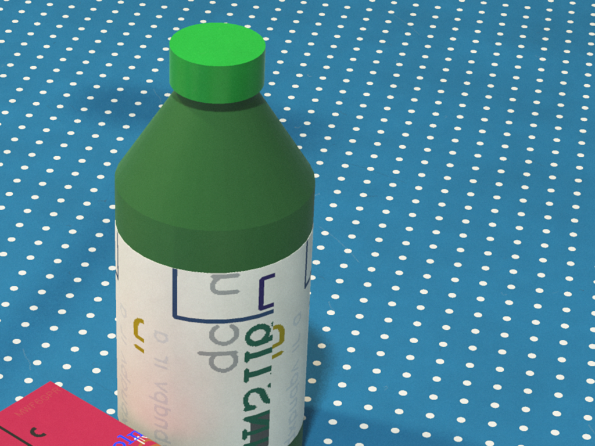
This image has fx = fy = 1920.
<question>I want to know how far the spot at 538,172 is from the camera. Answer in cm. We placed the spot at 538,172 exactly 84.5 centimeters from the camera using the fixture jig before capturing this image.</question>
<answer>84.5</answer>
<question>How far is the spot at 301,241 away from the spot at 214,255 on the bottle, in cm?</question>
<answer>3.3</answer>
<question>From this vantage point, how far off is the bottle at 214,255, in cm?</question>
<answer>59.6</answer>
